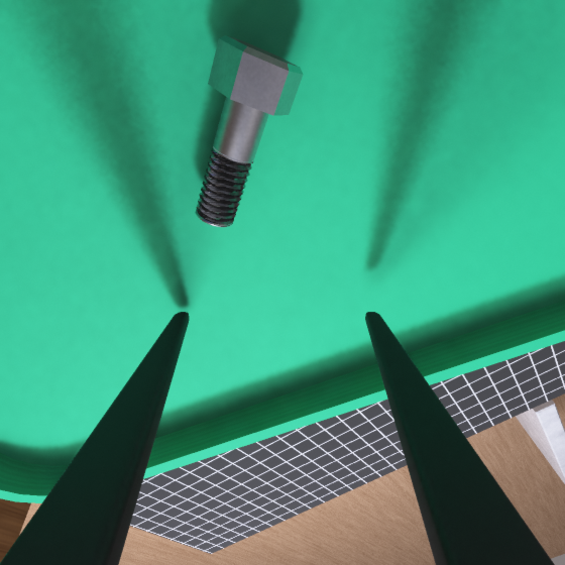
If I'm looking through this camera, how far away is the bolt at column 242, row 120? 0.094 m
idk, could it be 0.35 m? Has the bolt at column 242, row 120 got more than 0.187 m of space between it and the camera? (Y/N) N
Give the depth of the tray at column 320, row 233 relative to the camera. 0.133 m
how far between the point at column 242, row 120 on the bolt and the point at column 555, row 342 0.16 m
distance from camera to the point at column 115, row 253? 0.127 m
